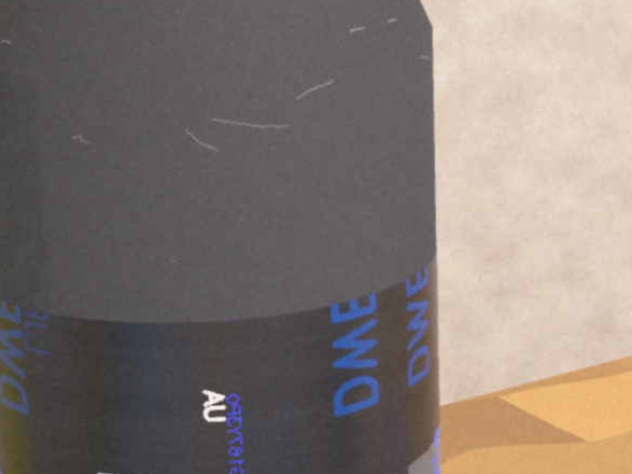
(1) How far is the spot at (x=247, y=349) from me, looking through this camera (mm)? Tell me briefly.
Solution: 288mm.
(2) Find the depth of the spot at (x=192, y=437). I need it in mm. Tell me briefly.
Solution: Close to 291mm.
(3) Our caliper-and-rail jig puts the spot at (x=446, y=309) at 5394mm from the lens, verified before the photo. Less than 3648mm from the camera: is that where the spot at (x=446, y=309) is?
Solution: no
